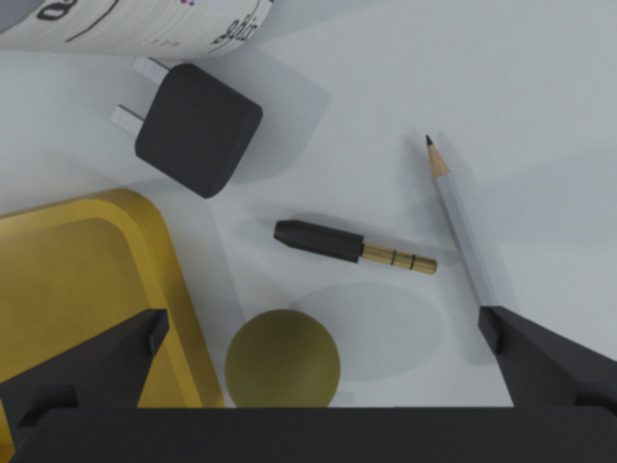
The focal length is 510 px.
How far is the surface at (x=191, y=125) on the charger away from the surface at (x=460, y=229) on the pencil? 0.105 m
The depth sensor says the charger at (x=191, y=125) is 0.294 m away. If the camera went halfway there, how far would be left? 0.147 m
